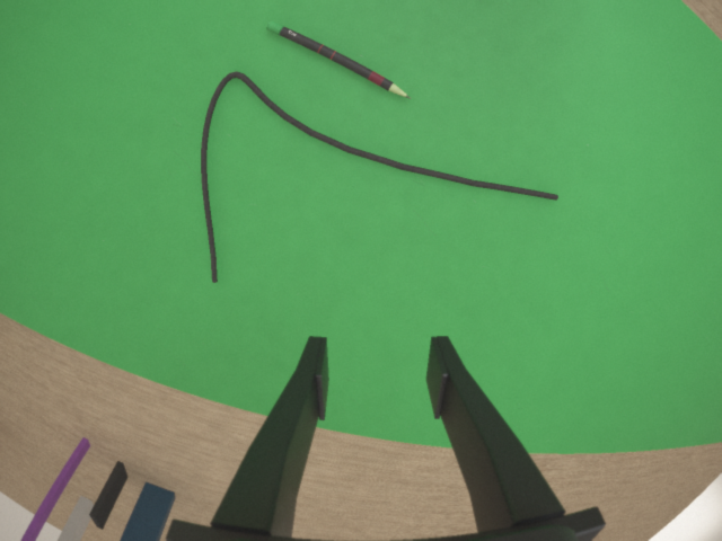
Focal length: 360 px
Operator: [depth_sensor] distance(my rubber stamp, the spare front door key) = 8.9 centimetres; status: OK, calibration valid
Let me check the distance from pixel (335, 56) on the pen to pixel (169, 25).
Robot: Approx. 15.4 centimetres.
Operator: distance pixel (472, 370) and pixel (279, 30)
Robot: Approx. 37.6 centimetres.
